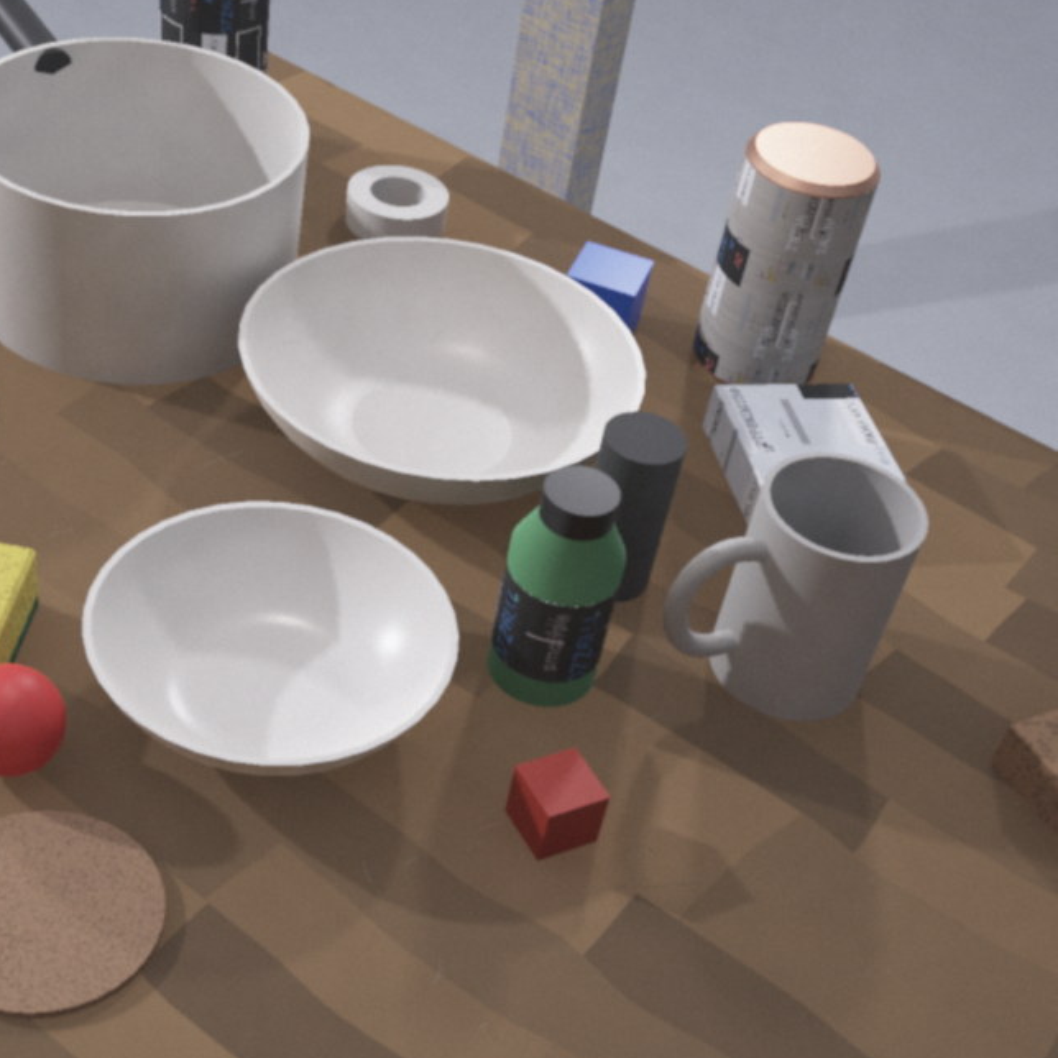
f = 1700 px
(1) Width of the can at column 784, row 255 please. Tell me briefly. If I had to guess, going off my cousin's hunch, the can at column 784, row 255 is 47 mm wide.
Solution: For the can at column 784, row 255, the width is 64 mm.
